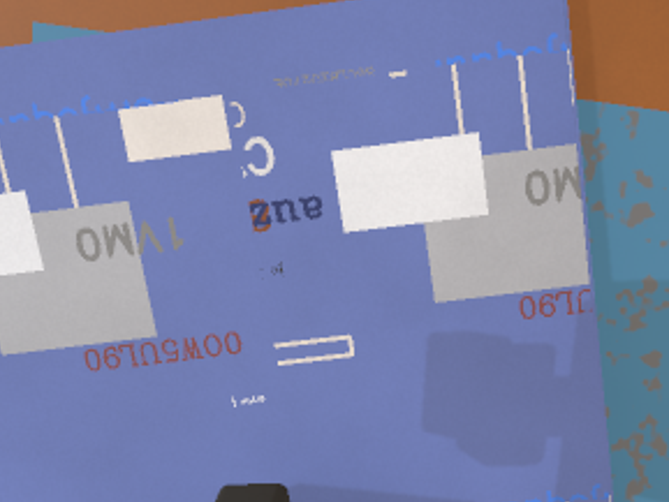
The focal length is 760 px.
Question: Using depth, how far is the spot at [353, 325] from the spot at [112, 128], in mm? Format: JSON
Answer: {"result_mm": 63}

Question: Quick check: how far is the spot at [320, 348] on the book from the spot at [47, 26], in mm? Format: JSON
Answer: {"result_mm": 92}

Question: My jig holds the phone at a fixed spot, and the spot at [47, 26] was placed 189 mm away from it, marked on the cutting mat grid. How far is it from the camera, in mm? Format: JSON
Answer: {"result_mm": 189}

